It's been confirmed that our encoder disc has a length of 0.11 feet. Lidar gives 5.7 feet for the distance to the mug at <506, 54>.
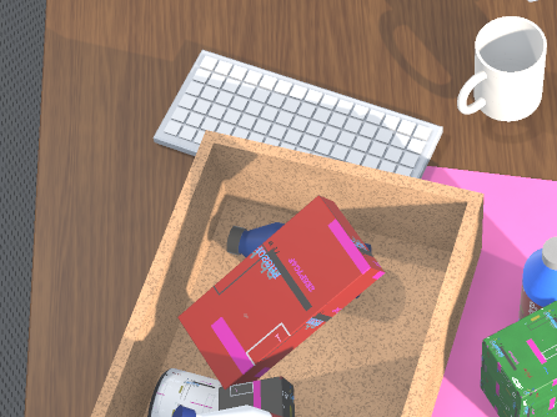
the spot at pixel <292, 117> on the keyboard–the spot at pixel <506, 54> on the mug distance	0.8 feet.
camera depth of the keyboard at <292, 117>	5.7 feet.
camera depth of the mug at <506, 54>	5.7 feet.
